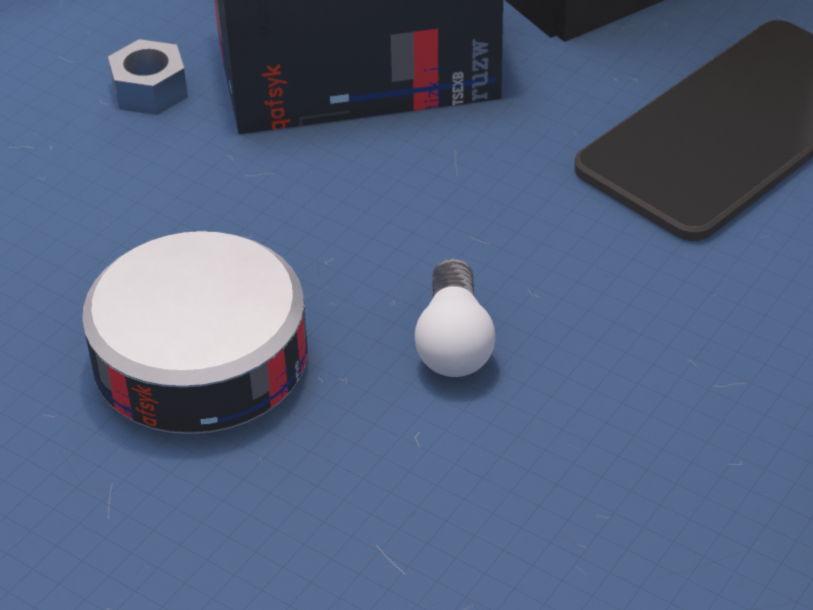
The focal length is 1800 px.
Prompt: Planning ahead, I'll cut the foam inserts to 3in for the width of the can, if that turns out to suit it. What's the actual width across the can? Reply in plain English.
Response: Looks like 3.3in.

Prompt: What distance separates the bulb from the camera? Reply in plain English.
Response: Around 27.2in.

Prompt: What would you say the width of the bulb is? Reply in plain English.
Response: Approximately 1.1in.

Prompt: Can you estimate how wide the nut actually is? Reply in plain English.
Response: 1.3in or so.

